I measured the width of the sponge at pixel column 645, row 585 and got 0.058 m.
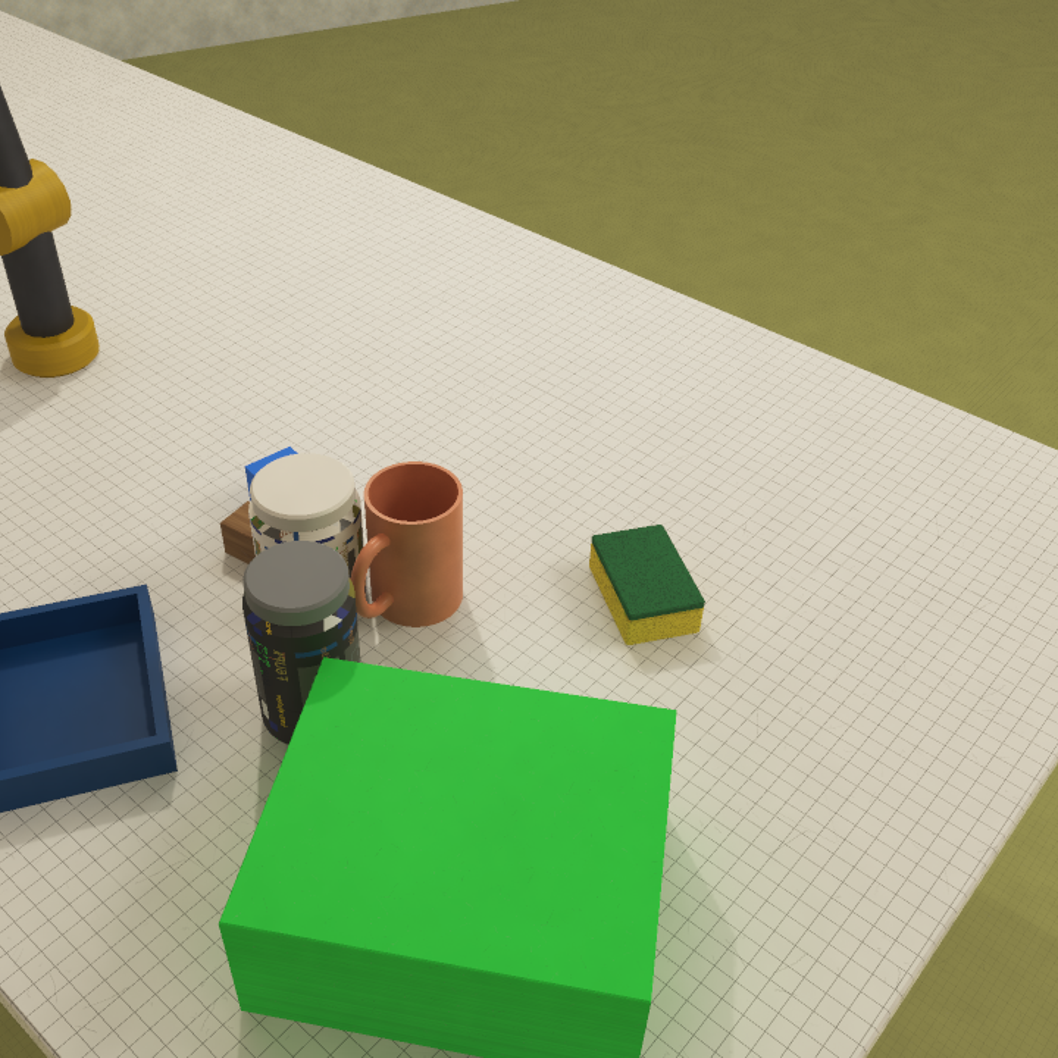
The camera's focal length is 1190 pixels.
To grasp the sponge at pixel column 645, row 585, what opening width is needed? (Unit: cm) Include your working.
Physical size ≈ 5.8 cm (from the question)
Answer: 5.8 cm
